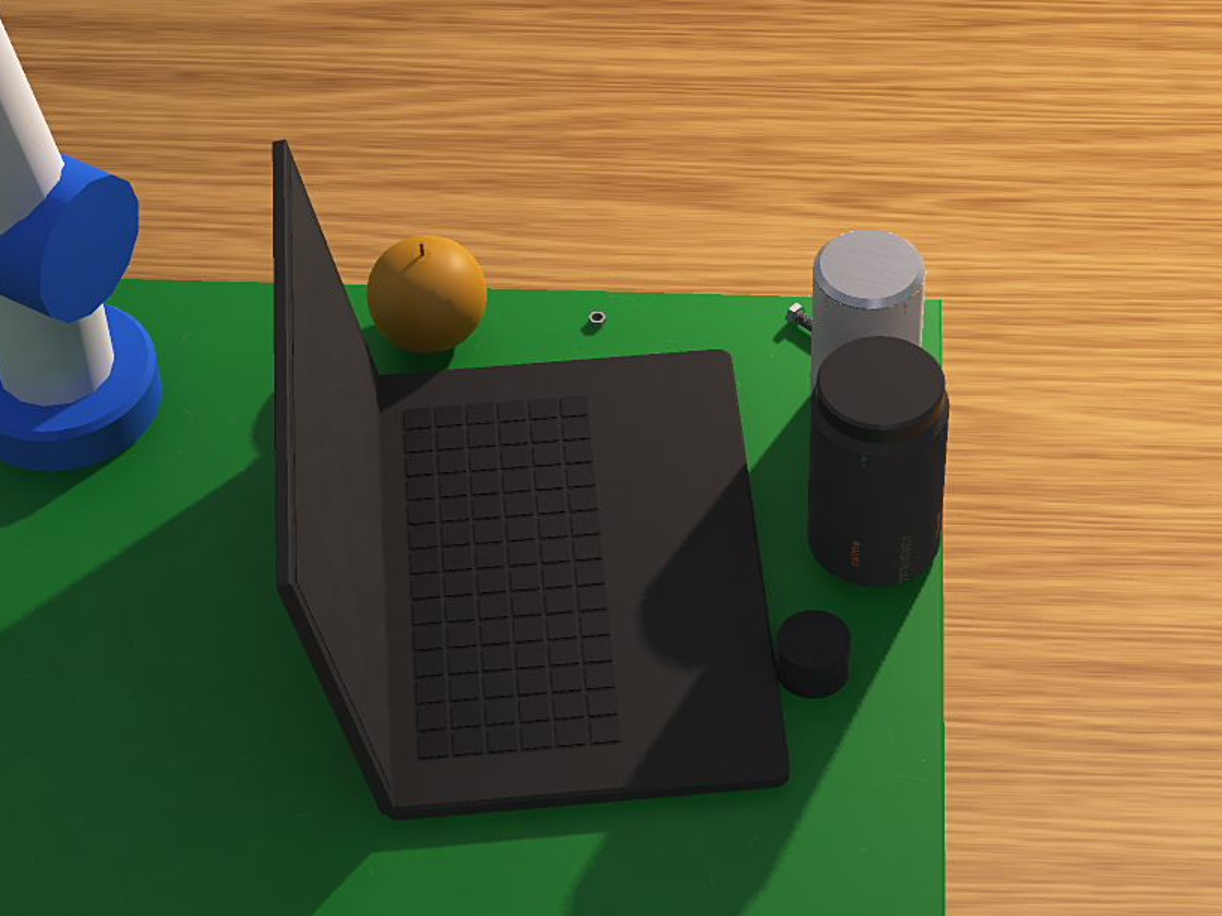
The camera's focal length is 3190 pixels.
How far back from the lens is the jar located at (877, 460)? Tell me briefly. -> 5.8 feet or so.
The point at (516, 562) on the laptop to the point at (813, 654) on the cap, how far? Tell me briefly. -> That's roughly 0.6 feet.
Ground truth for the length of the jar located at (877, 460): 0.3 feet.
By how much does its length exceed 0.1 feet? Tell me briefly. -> That would be 0.2 feet.
